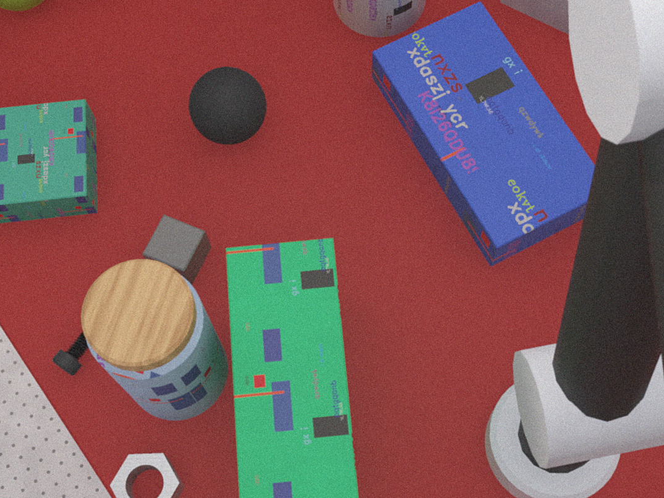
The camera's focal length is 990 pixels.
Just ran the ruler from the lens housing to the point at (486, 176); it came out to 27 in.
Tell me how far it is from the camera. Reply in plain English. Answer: 27 in from the camera.
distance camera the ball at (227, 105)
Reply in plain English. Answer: Depth: 27.3 in.
